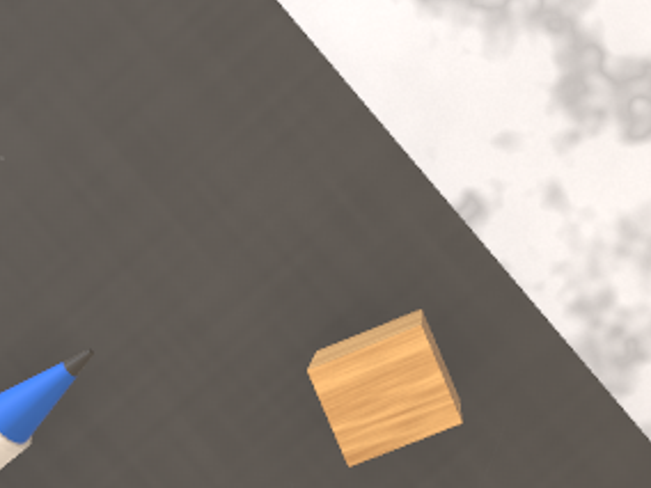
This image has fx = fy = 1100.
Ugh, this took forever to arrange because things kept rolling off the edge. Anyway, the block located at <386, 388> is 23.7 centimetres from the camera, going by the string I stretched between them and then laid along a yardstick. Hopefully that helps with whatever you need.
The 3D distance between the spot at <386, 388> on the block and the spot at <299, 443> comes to 3.5 centimetres.
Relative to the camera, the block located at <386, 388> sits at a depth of 23.7 centimetres.
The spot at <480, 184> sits 25.2 centimetres from the camera.
